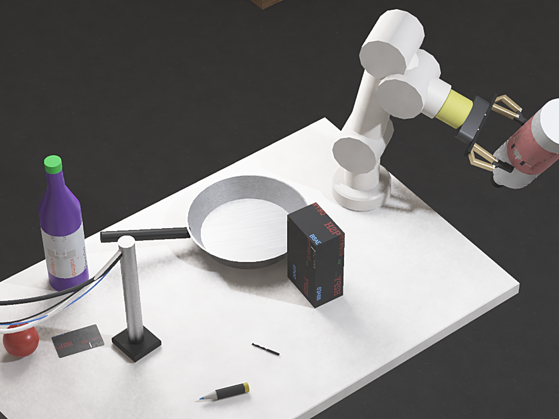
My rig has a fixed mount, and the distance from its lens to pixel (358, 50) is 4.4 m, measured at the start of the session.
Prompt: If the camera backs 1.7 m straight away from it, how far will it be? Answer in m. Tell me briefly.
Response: Going by the figure you gave, it's 6.1 m.

